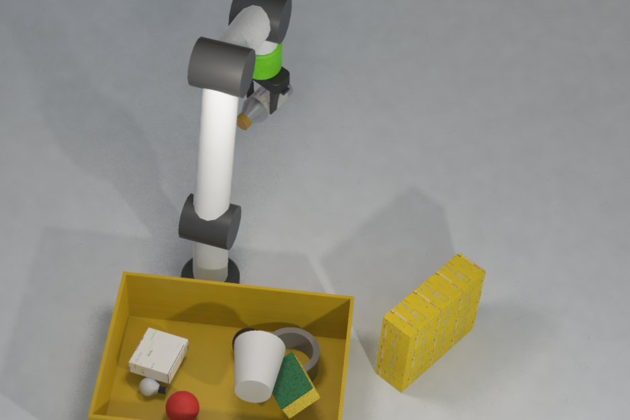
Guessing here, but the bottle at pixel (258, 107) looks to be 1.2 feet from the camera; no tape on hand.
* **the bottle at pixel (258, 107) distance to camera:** 8.6 feet
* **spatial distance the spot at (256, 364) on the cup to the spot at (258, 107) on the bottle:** 1.7 feet
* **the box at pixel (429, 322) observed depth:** 7.9 feet
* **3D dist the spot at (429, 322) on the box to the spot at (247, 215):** 1.6 feet
